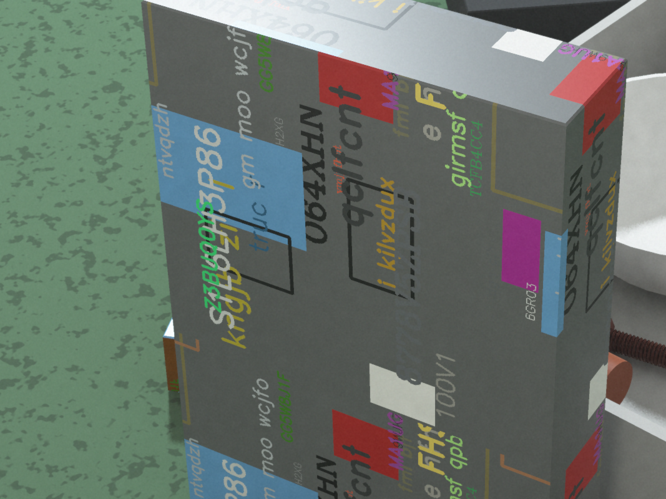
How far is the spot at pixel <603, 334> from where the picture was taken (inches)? Approximately 33.2 in
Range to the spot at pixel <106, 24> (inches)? Approximately 53.8 in
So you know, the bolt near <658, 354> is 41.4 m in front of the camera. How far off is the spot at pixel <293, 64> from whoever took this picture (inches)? Approximately 31.2 in
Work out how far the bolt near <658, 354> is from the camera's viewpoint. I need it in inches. It looks closer to 41.4 in, so I'd double-check that 41.4 m.
